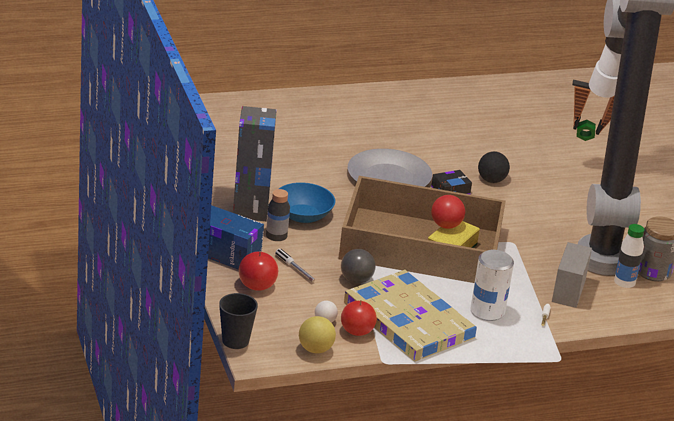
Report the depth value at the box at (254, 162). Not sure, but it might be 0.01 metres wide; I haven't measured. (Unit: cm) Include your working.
True span ≈ 6.8 cm
Edges: (236, 162), (271, 165)
Span in pixels = √((271 - 236)² + (165 - 162)²) = 35 px
Focal length ≈ 1760 px
Depth = focal length · true span / span in pixels = 1760 · 6.8 / 35 = 341.9 cm
